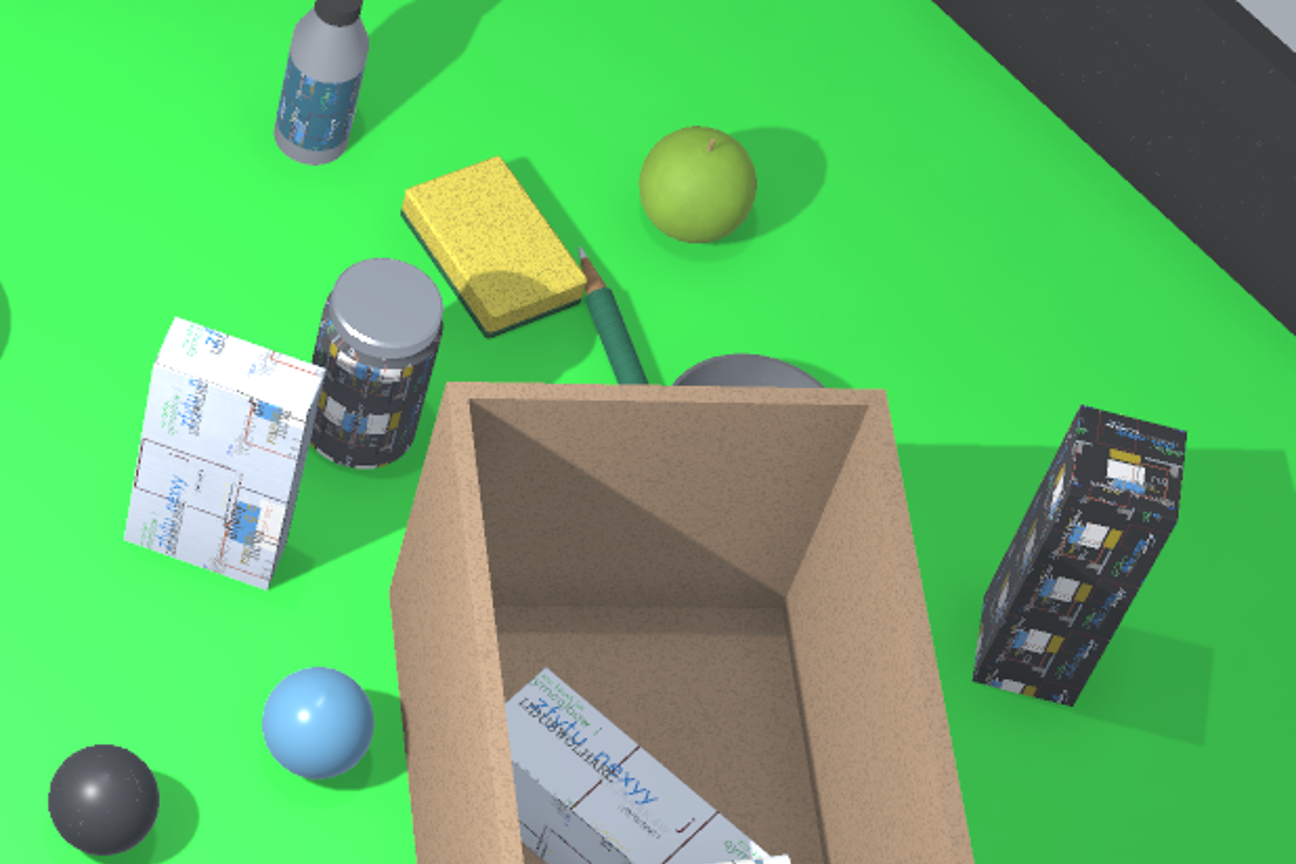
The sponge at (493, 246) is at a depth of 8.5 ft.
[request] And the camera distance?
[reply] 8.5 ft
